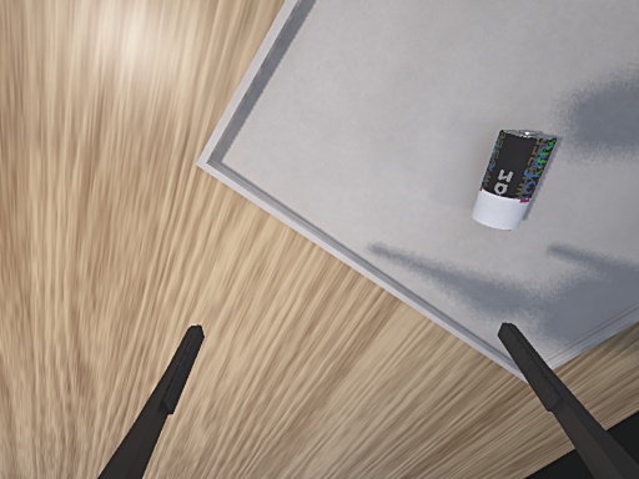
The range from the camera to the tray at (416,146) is 6.8 inches.
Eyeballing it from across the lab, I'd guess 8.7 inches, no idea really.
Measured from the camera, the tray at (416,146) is 6.8 inches away.
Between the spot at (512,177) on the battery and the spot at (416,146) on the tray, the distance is 2.1 inches.
